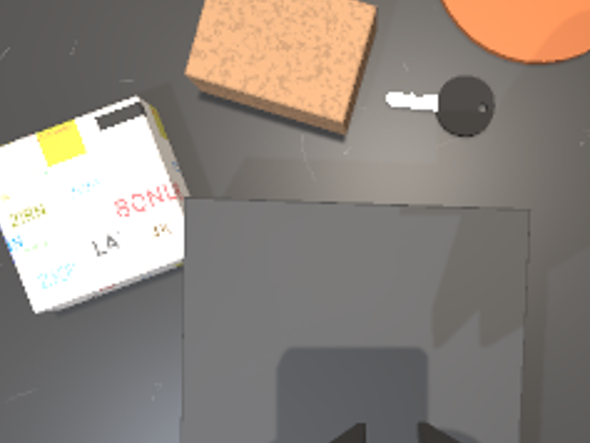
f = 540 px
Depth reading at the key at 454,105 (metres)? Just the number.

0.241

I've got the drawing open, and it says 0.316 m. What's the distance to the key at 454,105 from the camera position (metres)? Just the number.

0.316

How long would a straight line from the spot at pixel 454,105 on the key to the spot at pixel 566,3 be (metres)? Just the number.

0.088

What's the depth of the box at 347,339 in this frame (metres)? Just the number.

0.266

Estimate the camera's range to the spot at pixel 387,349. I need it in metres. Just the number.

0.263

